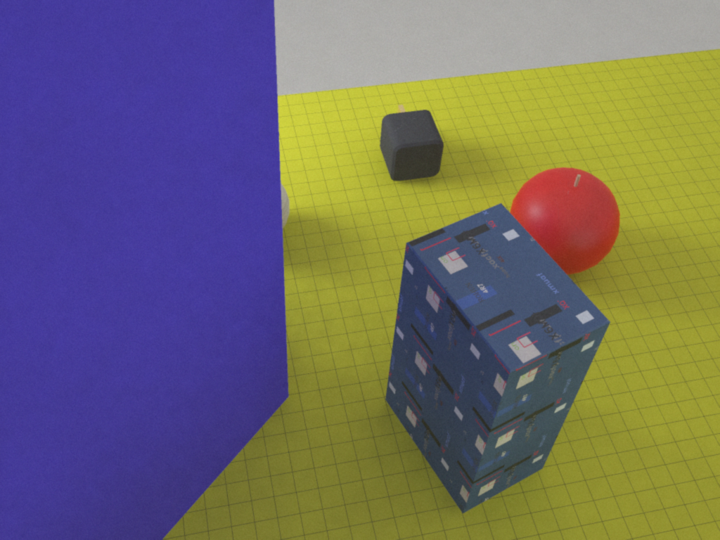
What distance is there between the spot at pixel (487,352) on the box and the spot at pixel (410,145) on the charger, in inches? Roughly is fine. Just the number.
12
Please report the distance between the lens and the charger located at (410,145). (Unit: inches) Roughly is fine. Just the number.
27
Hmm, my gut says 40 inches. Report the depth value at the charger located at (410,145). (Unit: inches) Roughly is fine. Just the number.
27
